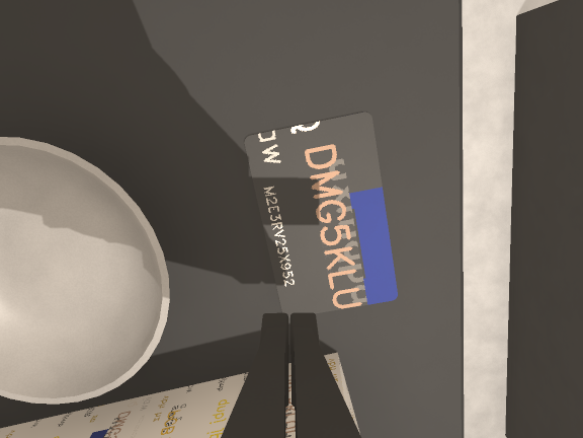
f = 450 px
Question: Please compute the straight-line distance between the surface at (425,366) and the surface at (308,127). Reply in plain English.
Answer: It comes to 12.7 centimeters.

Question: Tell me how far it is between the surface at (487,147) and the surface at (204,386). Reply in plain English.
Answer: I get 87 centimeters.

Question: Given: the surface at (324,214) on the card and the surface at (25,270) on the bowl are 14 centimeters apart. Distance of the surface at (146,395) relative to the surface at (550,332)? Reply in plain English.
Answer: I get 86.2 centimeters.

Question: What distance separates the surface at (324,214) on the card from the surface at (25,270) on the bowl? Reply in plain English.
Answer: You said it's 14 centimeters.

